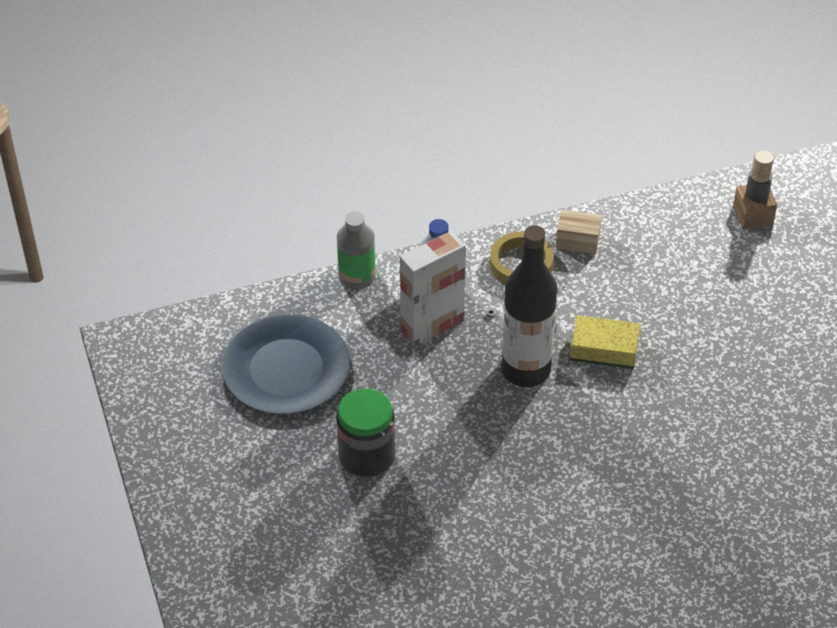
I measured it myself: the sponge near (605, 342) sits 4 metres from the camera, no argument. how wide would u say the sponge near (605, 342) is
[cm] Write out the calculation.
Distance from the camera = 400.0 cm (as stated)
Edges: (573, 337), (637, 346)
Span in pixels = √((637 - 573)² + (346 - 337)²) = 65 px
Focal length ≈ 1920 px
Real span = distance from the camera × span in pixels / focal length = 400.0 × 65 / 1920 = 13.5 cm
